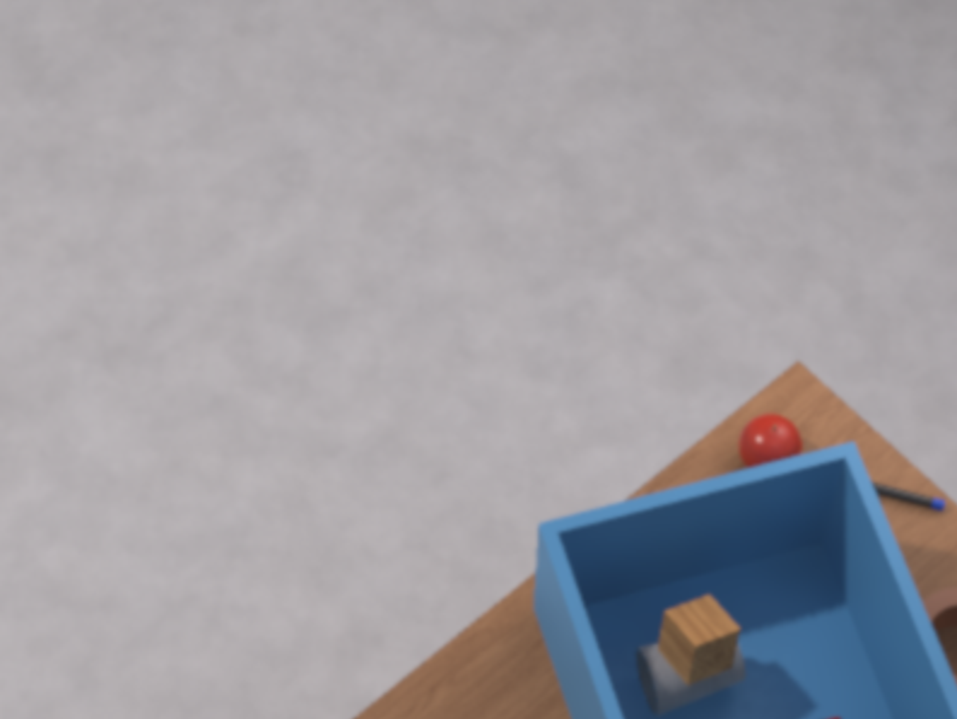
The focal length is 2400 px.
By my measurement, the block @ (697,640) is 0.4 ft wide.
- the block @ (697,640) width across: 0.4 ft.
